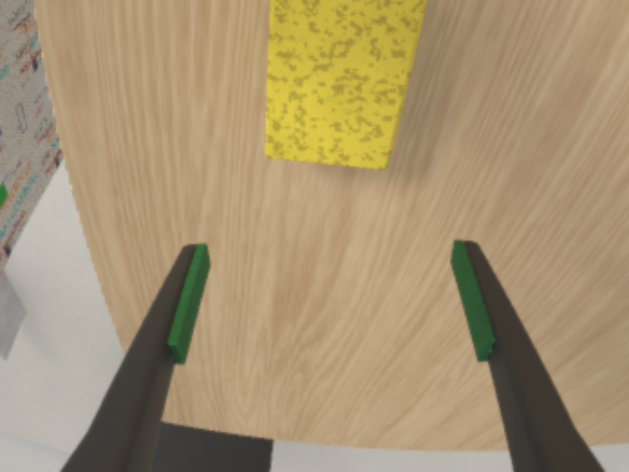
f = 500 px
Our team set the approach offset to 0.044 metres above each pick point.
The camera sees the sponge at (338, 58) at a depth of 0.196 metres.
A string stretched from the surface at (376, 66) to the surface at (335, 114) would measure 0.031 metres.
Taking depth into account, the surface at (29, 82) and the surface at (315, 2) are 0.812 metres apart.
